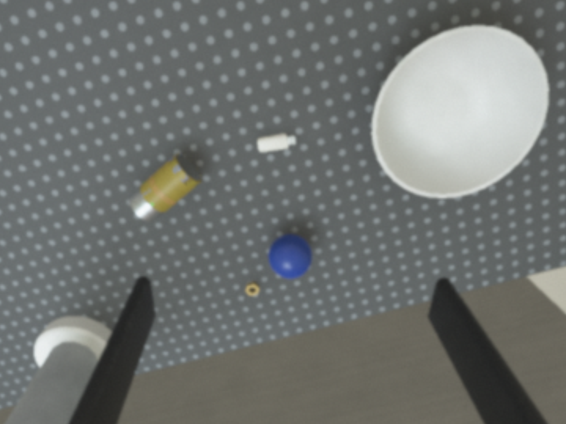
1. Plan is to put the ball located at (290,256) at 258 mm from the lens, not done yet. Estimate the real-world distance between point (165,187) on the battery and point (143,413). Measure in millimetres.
646
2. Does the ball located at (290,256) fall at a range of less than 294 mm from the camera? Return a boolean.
false
